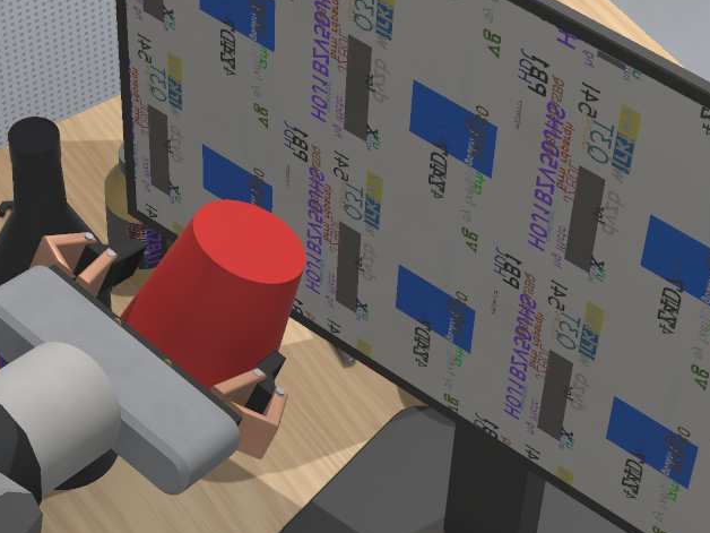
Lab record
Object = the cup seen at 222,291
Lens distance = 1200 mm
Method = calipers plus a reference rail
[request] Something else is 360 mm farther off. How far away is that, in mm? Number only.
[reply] 1560
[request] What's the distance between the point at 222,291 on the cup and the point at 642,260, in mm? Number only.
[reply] 225
